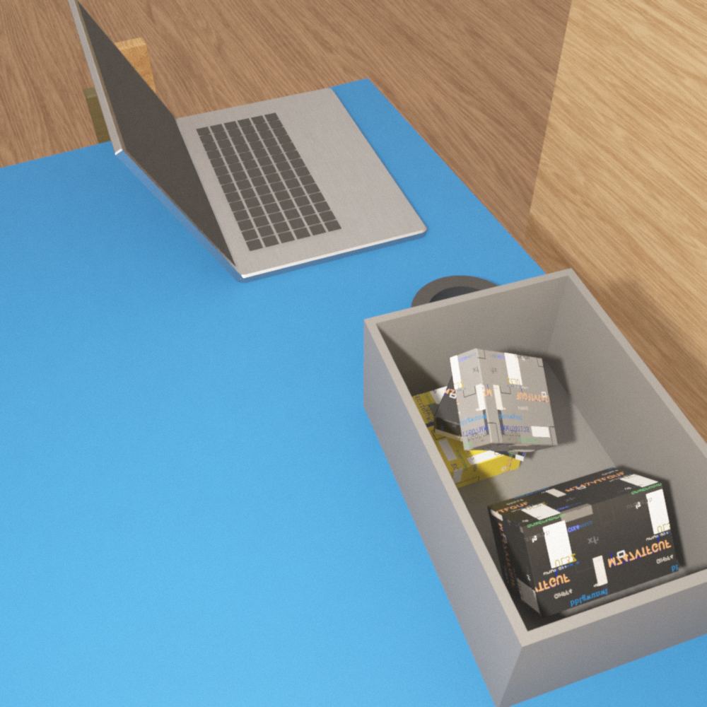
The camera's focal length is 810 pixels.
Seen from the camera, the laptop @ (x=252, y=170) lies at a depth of 101 centimeters.
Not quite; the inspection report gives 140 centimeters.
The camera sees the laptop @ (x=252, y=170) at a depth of 140 centimeters.
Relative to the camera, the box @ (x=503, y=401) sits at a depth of 86 centimeters.
